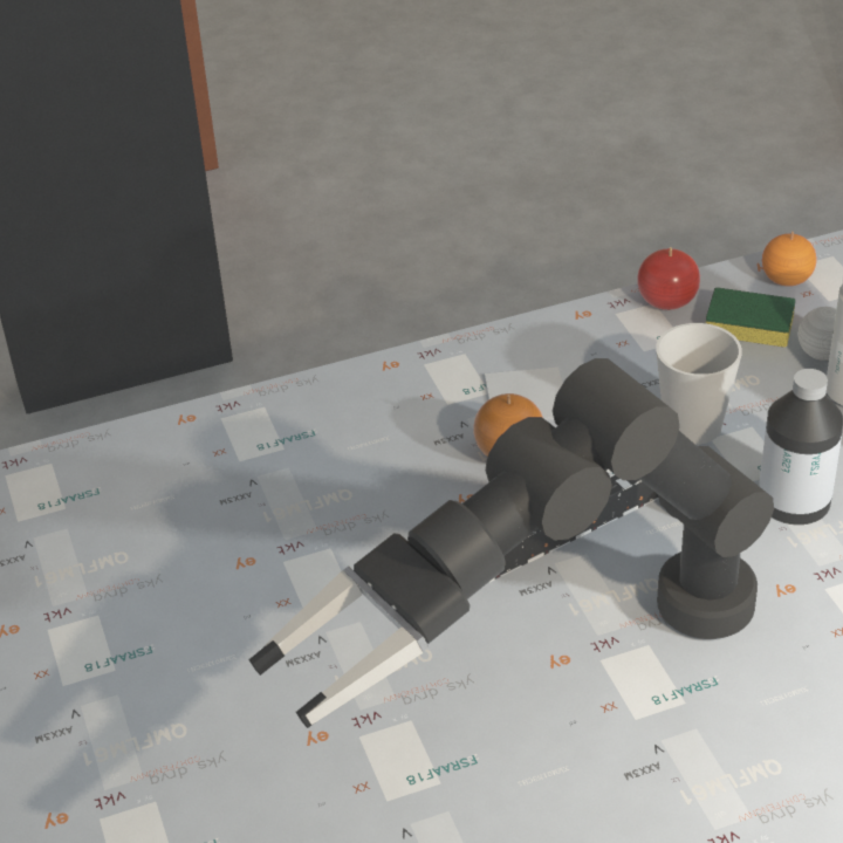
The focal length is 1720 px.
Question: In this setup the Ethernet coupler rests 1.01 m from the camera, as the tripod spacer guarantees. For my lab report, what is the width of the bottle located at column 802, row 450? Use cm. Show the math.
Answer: Distance ≈ 158.8 cm
Edges: (765, 442), (838, 451)
Span in pixels = sqrt((838 - 765)^2 + (451 - 442)^2) = 74 px
True span = distance * span in pixels / focal length = 158.8 * 74 / 1720 = 6.8 cm
